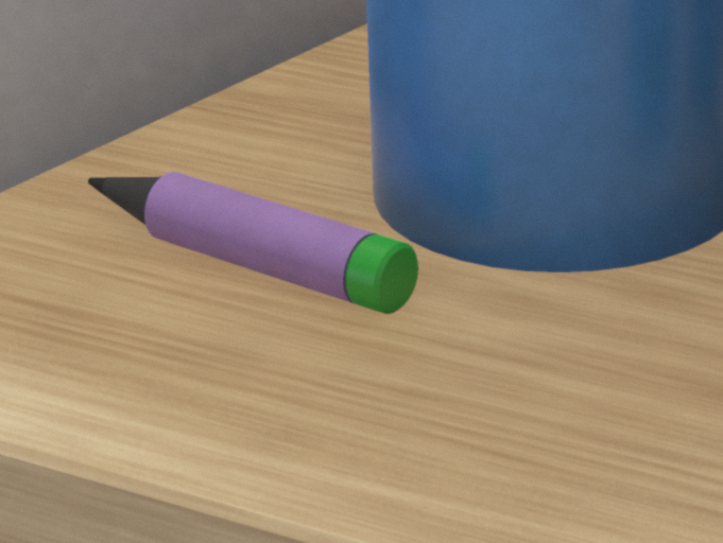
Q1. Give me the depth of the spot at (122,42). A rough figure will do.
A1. 66 centimetres

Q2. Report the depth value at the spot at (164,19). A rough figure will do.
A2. 67 centimetres

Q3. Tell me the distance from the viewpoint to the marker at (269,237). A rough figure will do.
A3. 59 centimetres

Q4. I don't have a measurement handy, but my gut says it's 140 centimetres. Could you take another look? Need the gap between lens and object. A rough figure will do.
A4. 59 centimetres

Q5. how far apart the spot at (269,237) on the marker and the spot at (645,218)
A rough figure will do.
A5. 9 centimetres

